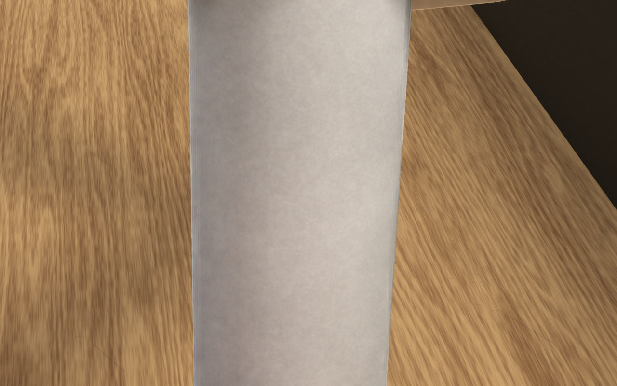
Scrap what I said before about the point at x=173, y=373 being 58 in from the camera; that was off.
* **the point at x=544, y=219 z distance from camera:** 36.5 in
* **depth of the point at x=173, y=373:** 30 in
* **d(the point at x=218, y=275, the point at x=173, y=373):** 17.8 in
